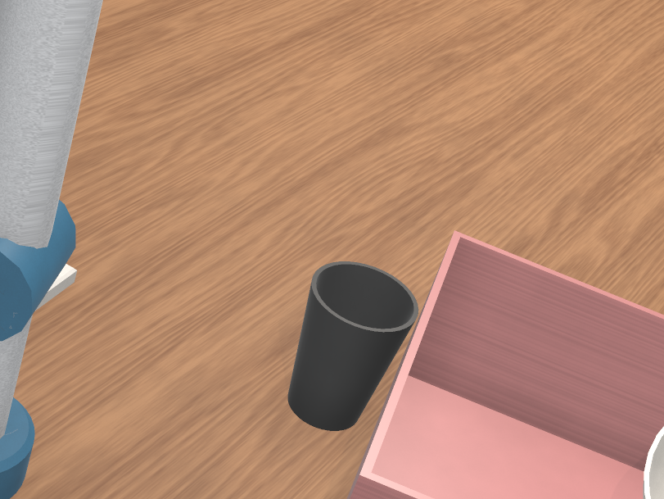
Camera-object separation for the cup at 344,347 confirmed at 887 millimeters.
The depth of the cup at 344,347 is 887 millimeters.
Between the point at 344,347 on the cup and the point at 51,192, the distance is 243 millimeters.
